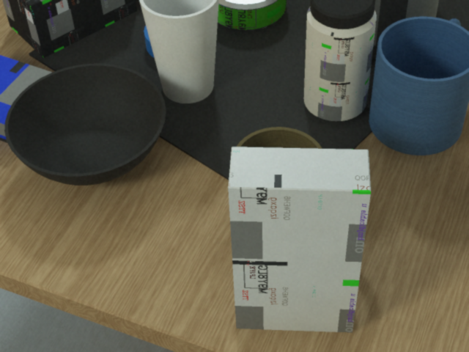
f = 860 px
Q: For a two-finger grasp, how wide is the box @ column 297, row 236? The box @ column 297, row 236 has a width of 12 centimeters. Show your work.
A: True size ≈ 12.0 cm (as stated)
So the width is 12.0 cm.
